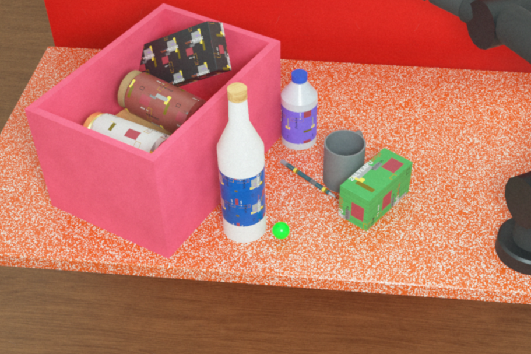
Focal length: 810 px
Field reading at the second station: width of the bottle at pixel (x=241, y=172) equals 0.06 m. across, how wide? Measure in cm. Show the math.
Actual size ≈ 6.0 cm, as given
So the width is 6.0 cm.
